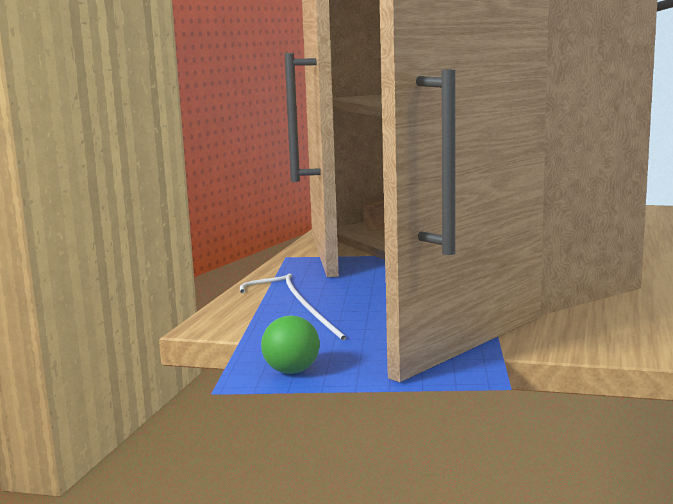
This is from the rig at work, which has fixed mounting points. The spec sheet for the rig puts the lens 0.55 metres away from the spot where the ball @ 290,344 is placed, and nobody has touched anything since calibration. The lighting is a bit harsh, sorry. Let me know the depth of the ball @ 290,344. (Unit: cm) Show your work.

Distance from the camera = 55.0 cm (your figure)
No estimate is needed, so the answer is 55.0 cm.
